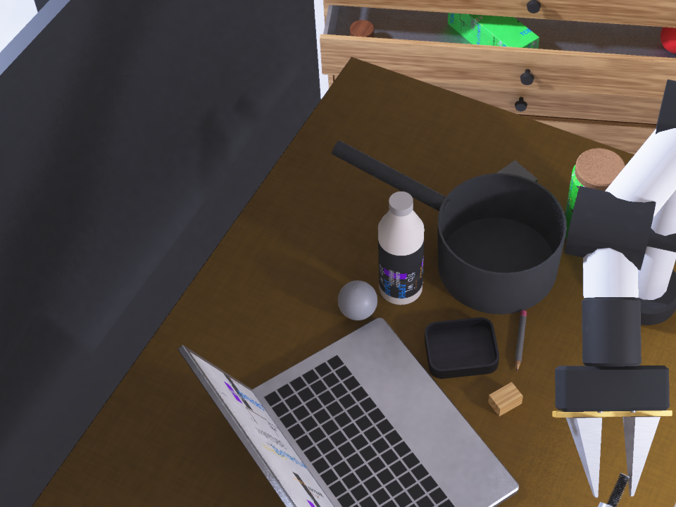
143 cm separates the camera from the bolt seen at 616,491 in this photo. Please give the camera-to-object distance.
143 cm
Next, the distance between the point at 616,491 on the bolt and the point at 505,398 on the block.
42 cm
